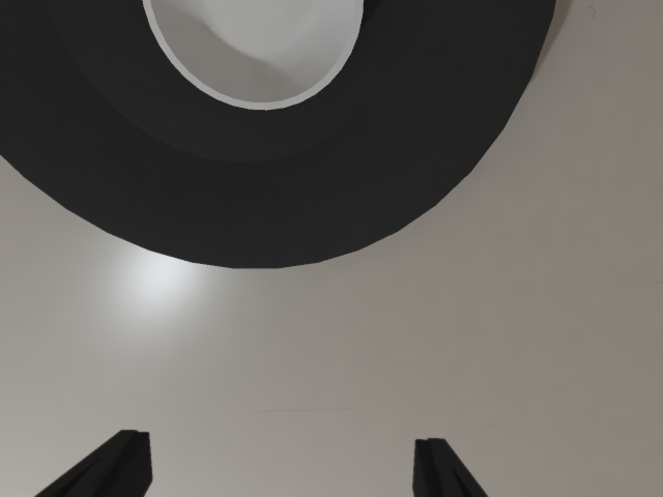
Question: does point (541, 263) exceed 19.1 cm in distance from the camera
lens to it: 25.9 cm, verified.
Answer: yes

